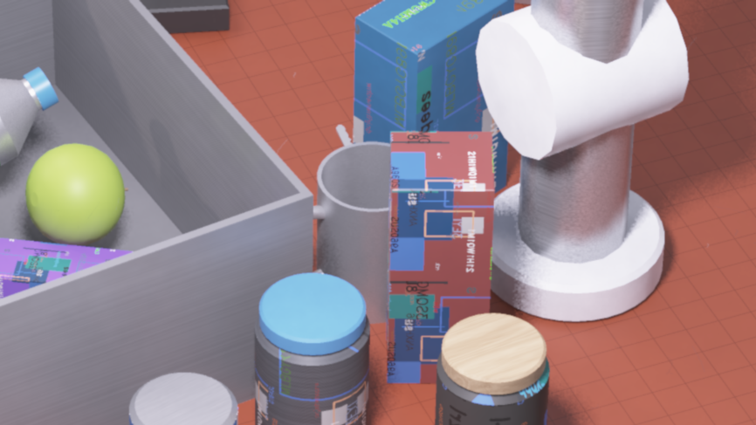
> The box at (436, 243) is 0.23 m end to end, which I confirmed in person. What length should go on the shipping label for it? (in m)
0.23 meters
